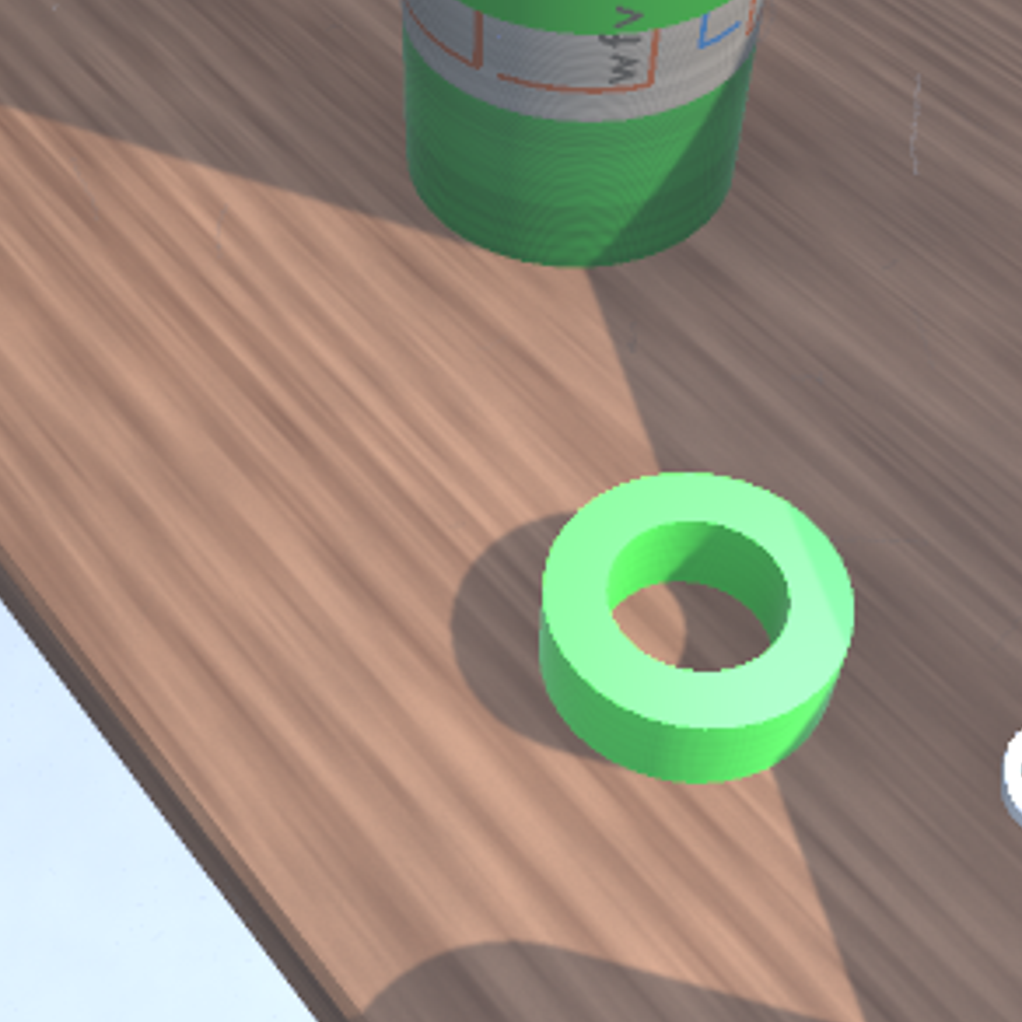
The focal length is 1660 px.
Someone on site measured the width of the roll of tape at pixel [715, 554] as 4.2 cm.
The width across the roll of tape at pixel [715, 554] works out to 4.2 cm.
